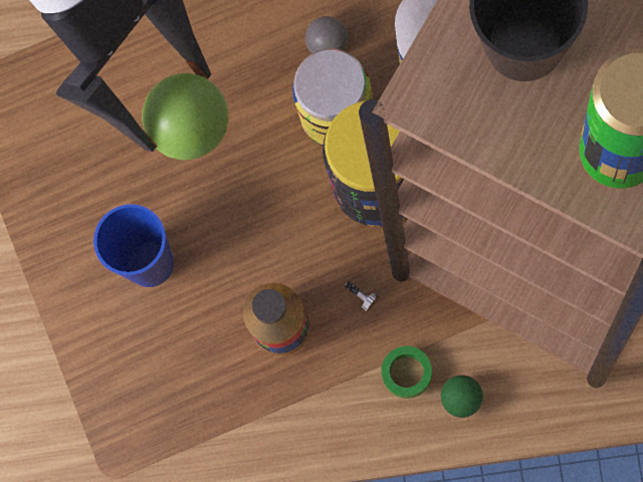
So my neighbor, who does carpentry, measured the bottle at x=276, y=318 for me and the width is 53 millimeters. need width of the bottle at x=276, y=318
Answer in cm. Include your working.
True size ≈ 5.3 cm (your figure)
Answer: 5.3 cm
